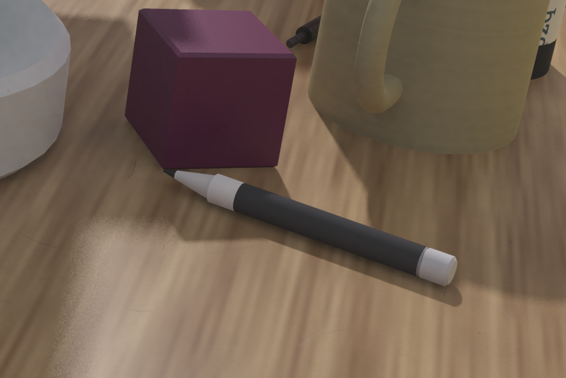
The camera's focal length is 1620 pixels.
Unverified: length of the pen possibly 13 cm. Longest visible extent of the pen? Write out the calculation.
Distance: about 49.8 cm
Opposite edges: (163, 171), (454, 273)
Size in pixels = sqrt((454 - 163)^2 + (273 - 171)^2) = 308 px
Real size = distance * size in pixels / focal length = 49.8 * 308 / 1620 = 9.5 cm
